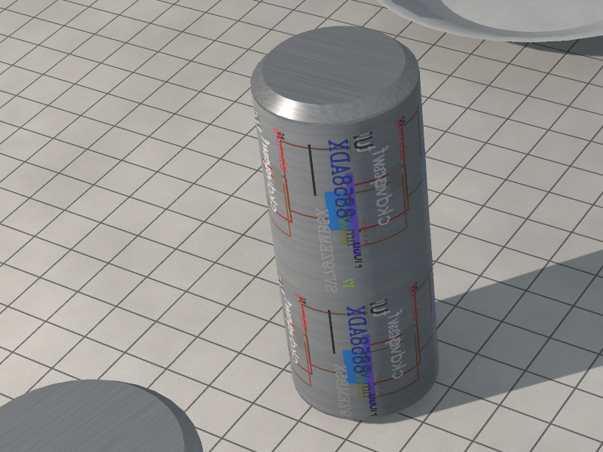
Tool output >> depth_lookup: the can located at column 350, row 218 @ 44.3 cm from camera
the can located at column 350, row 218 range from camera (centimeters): 44.3
